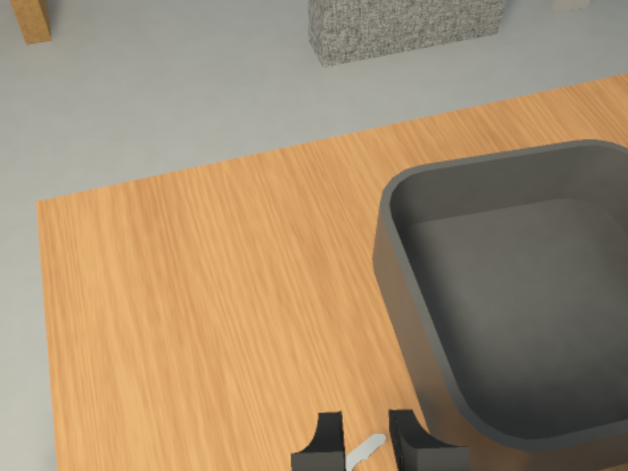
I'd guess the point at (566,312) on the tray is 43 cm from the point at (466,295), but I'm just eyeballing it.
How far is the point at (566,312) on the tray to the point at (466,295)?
4.9 cm.
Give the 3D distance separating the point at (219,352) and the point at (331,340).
5.4 cm.
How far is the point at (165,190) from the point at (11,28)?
190.1 cm.
